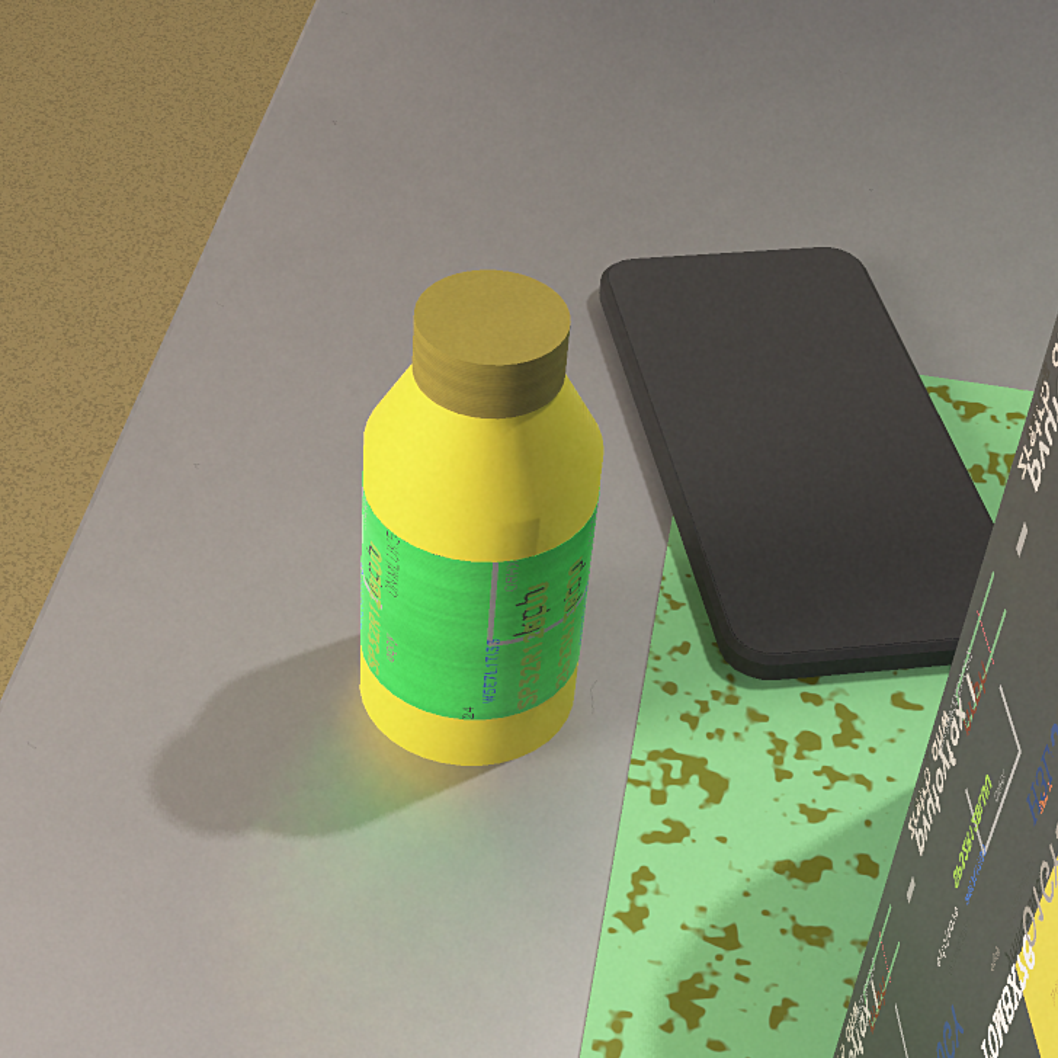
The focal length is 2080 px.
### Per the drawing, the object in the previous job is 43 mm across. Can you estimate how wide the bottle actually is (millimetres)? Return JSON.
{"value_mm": 47}

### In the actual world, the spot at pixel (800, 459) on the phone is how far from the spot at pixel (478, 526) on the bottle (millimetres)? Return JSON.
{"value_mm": 140}

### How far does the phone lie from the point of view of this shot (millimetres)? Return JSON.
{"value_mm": 514}

